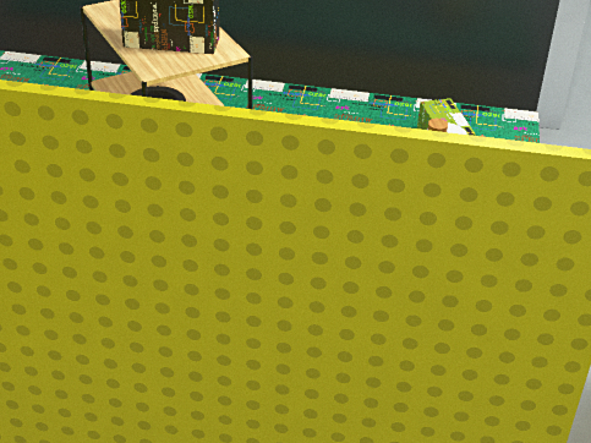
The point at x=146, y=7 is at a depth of 5.2 feet.
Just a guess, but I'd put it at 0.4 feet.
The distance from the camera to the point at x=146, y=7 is 5.2 feet.
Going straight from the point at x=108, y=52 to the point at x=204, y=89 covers 2 feet.
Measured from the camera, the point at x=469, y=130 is 6.2 feet away.
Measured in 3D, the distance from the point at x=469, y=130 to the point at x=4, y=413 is 3.3 feet.
